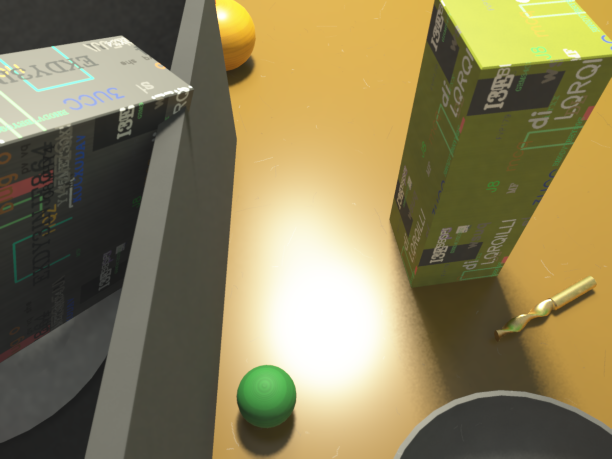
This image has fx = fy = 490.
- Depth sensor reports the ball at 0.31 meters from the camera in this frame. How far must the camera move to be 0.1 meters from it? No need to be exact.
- 0.21 meters.
